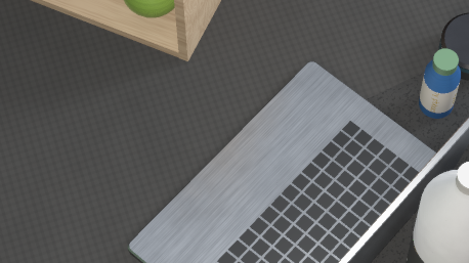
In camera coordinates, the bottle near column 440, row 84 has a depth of 1.76m.
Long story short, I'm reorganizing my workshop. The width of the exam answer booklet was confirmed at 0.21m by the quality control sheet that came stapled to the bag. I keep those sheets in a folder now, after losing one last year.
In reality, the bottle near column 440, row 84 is 0.04m wide.
